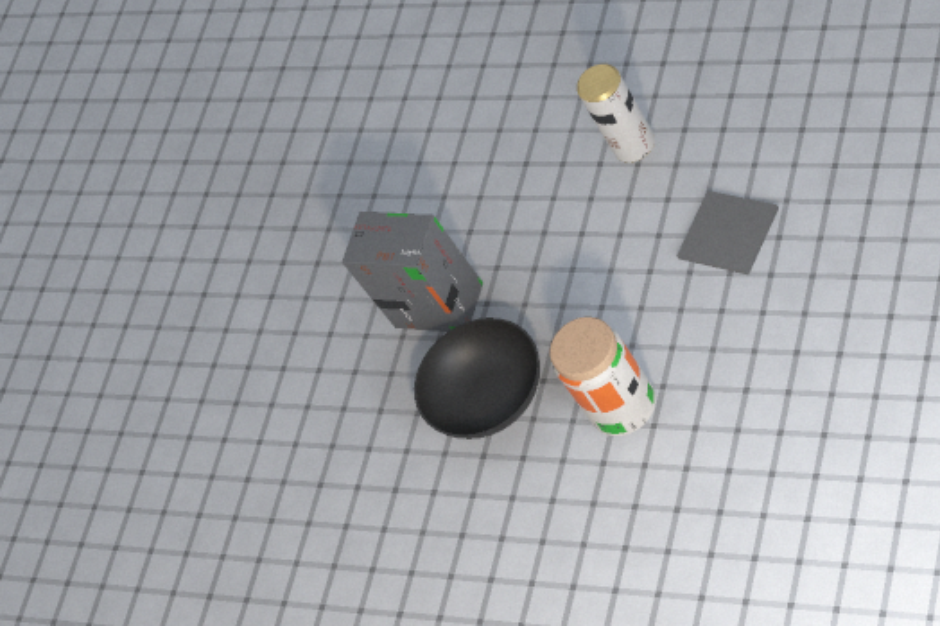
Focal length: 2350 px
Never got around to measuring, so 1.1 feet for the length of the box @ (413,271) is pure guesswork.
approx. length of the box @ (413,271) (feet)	0.6
